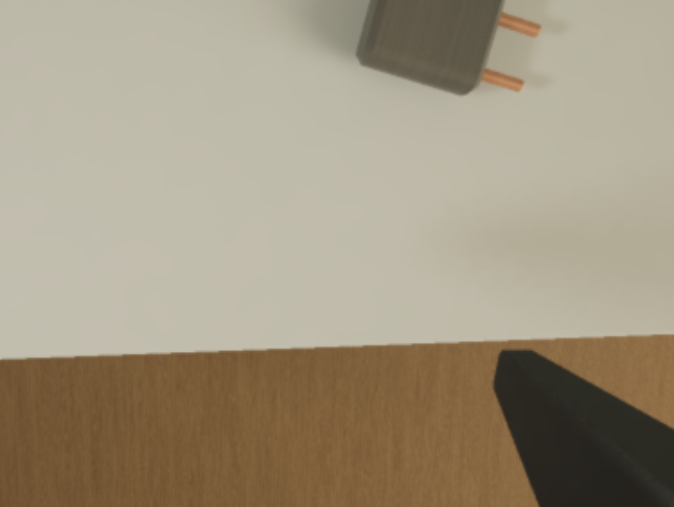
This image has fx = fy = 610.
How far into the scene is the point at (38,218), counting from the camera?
~195 millimetres

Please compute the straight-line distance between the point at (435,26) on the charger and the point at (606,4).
~73 millimetres

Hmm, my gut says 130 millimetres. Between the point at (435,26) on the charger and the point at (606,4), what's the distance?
~73 millimetres

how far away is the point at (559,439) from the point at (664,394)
~1498 millimetres

